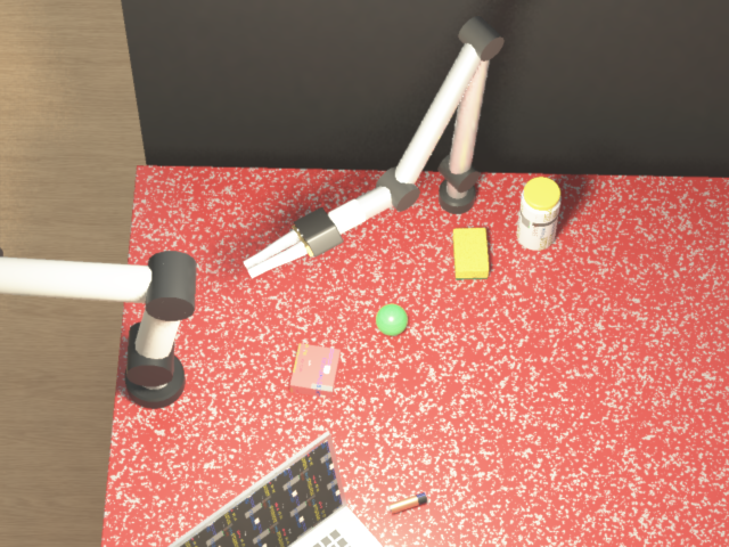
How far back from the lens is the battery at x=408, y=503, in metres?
3.43
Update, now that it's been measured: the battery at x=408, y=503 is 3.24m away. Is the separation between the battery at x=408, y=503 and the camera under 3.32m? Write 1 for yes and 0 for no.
1
